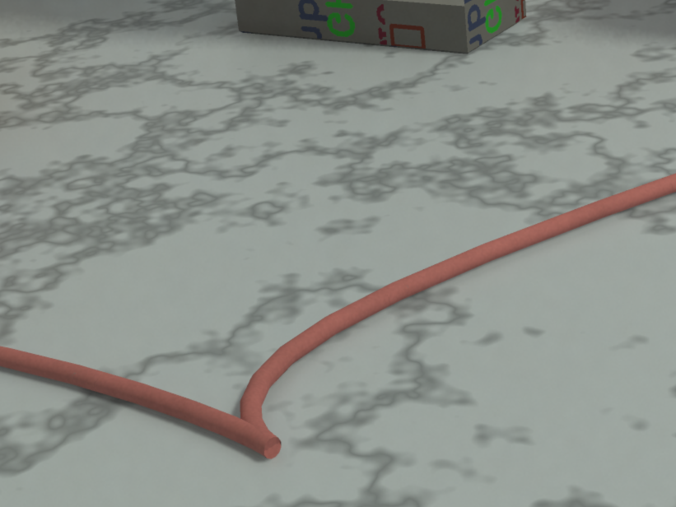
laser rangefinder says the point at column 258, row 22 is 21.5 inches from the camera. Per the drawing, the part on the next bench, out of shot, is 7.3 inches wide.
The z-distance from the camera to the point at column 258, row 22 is 21.5 inches.
